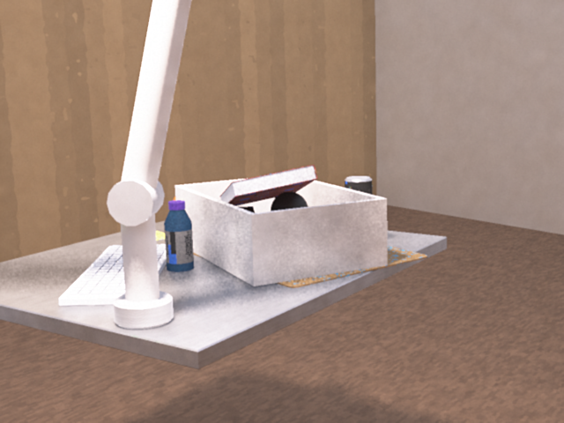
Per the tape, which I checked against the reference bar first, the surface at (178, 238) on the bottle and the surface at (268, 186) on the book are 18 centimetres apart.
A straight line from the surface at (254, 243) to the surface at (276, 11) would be 408 centimetres long.
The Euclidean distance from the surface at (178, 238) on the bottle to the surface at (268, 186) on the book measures 18 centimetres.
